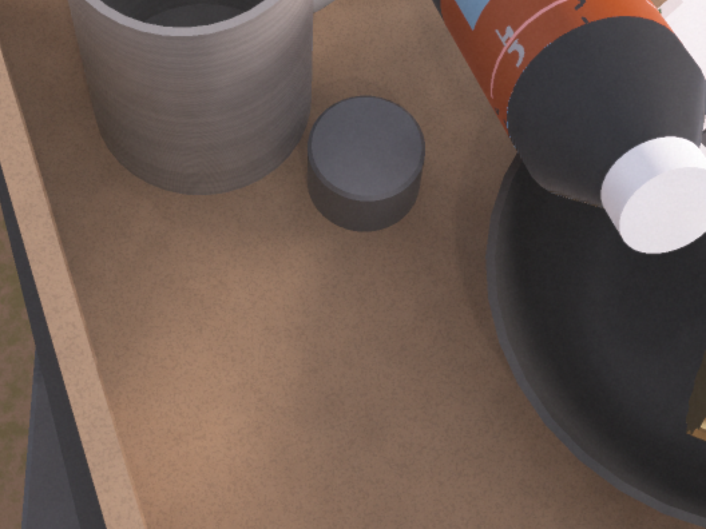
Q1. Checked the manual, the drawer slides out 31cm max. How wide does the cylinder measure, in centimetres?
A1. approximately 3.9 cm

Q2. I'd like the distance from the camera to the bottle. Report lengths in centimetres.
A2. approximately 45.9 cm

